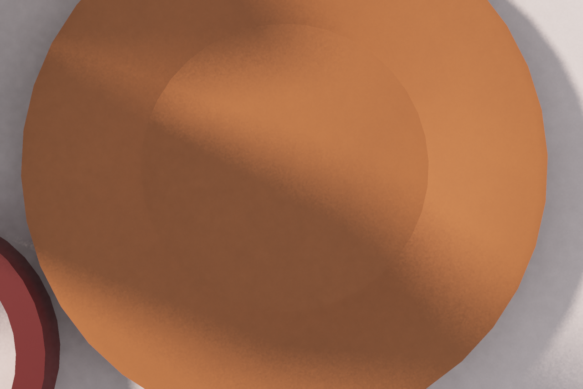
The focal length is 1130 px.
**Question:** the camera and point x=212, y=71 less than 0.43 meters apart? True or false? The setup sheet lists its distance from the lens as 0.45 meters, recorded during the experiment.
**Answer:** false

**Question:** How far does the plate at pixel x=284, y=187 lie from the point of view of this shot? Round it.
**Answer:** about 0.45 meters

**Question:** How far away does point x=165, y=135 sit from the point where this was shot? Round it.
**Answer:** about 0.45 meters

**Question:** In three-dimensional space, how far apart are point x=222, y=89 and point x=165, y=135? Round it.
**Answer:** about 0.03 meters

